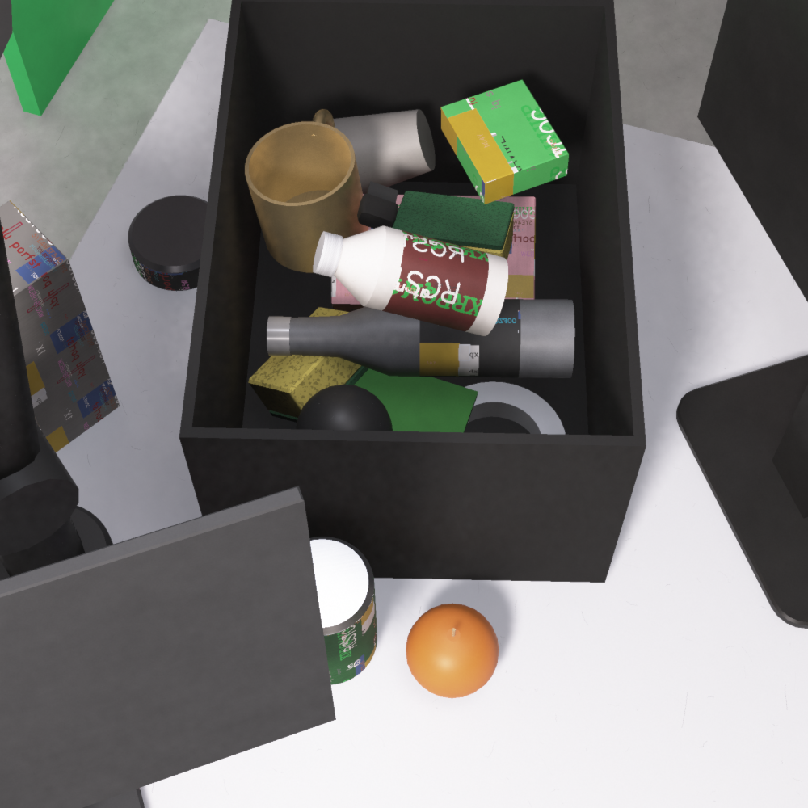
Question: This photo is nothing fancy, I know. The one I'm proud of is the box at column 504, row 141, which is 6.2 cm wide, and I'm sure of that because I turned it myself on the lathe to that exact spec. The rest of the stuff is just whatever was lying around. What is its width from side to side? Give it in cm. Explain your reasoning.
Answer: True span ≈ 6.2 cm (from the question)
No estimate is needed, so the answer is 6.2 cm.
